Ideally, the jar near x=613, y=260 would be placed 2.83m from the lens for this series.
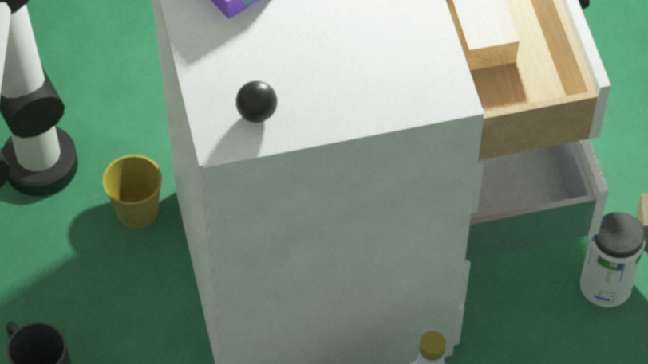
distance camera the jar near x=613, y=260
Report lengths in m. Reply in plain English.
It's about 2.37m away.
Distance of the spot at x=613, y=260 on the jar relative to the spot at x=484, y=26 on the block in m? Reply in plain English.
It comes to 0.42m.
